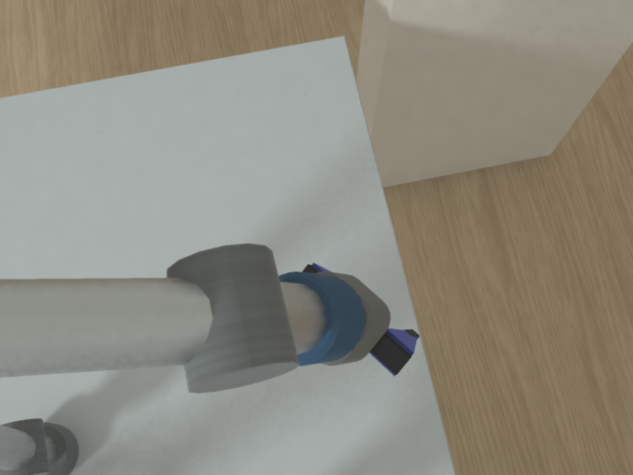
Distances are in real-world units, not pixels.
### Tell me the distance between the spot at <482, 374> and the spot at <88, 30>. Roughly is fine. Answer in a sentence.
In the real scene, the spot at <482, 374> and the spot at <88, 30> are separated by 131cm, point to point.

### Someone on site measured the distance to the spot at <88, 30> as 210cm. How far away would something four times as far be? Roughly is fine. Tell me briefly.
That comes to 840cm.

